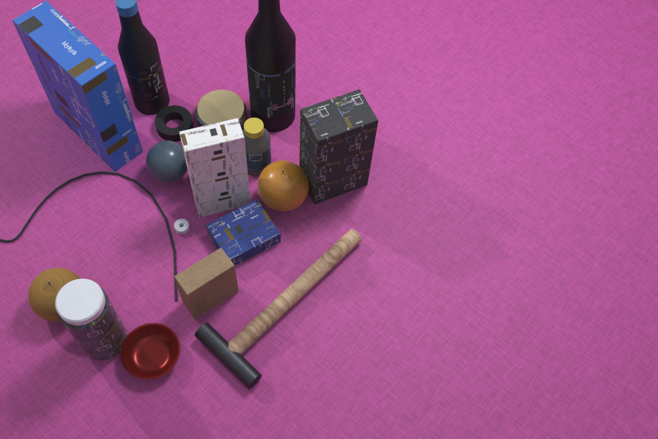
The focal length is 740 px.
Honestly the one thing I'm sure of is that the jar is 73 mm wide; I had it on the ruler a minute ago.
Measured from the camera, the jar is 1080 mm away.
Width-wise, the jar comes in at 73 mm.
